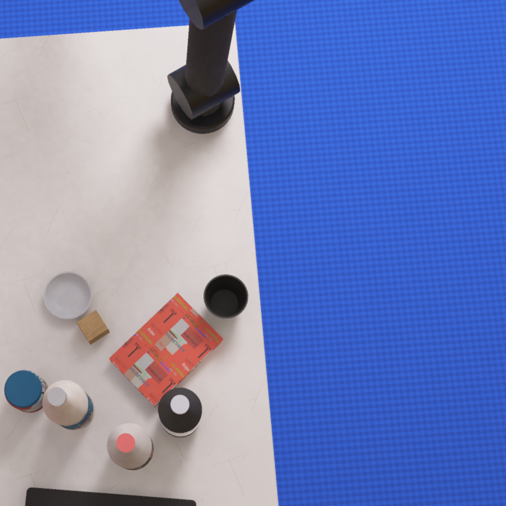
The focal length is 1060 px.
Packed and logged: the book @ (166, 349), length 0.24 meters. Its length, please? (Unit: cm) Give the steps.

True size = 24.0 cm, as given
So the length is 24.0 cm.
